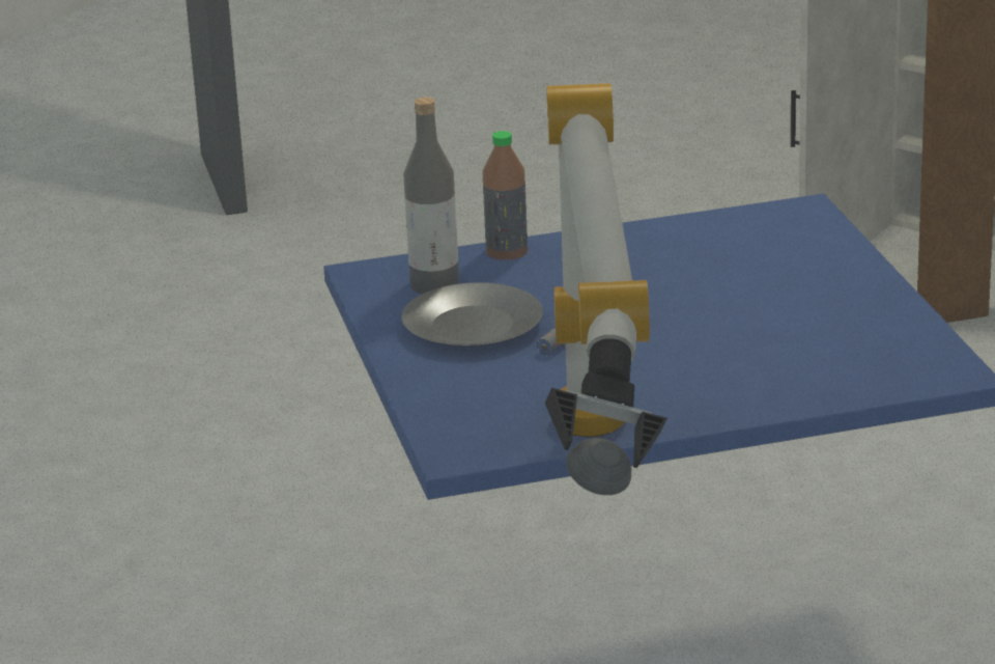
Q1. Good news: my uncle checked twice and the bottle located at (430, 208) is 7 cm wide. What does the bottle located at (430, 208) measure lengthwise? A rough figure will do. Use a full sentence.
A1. The longest visible dimension of the bottle located at (430, 208) is 28 cm.

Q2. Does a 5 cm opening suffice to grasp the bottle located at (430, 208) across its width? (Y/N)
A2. N

